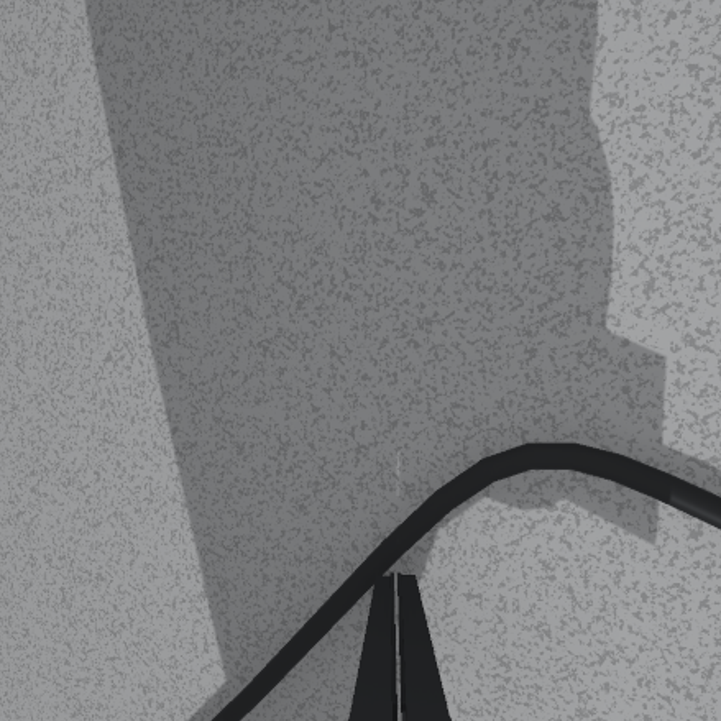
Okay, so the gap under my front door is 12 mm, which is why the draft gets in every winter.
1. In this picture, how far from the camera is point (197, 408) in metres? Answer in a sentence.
It's roughly 0.175 meters from the lens.
